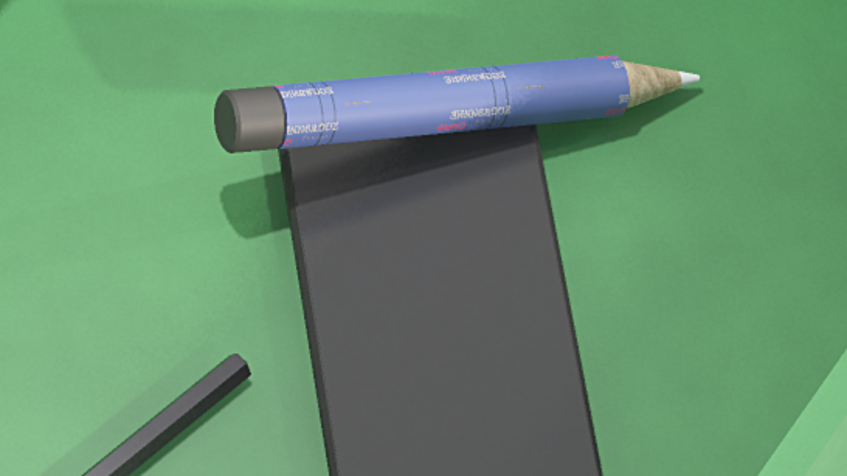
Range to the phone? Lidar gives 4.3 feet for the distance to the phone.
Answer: 4.3 feet
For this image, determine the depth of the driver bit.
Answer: ~4.2 feet
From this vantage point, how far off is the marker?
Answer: ~4.4 feet
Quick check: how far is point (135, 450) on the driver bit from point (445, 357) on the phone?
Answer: ~0.3 feet
